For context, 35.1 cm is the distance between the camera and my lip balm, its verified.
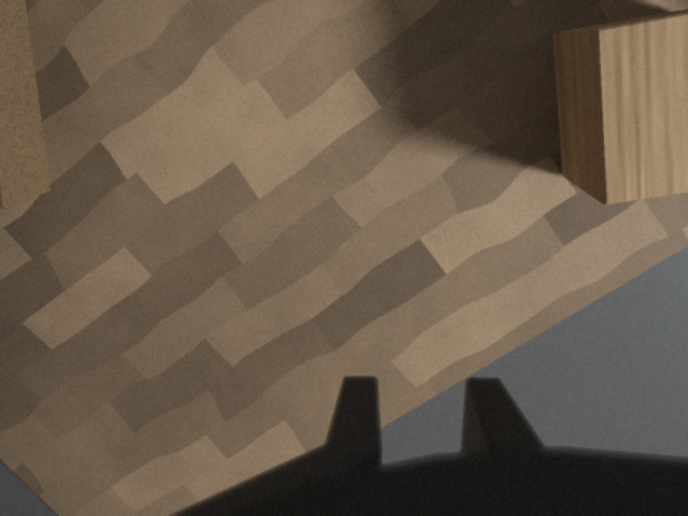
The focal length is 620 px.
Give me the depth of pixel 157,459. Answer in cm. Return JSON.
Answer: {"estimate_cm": 25.1}
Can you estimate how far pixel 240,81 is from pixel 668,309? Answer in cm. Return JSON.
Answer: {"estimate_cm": 16.9}
